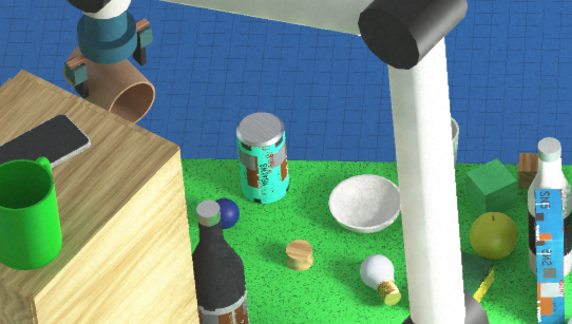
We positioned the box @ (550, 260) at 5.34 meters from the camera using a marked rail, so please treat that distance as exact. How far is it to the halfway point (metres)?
It works out to 2.67 meters.

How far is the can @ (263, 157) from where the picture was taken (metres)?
The depth is 5.56 meters.

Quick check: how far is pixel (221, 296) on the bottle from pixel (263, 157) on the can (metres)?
I get 0.33 meters.

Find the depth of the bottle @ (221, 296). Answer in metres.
5.29 meters.

